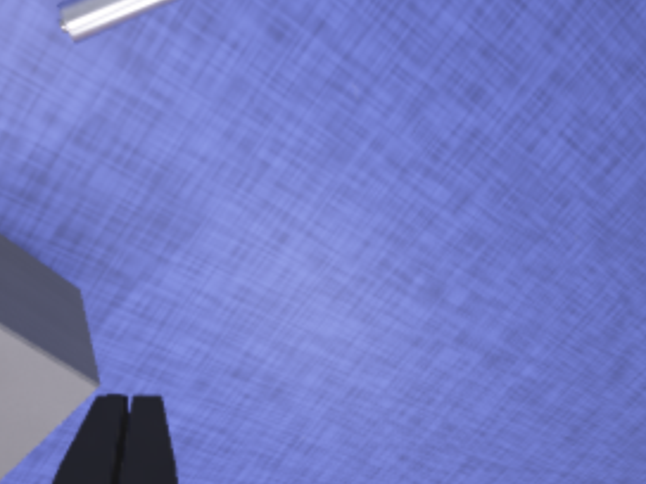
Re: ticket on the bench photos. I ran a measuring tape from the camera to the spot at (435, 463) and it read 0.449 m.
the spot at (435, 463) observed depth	0.449 m
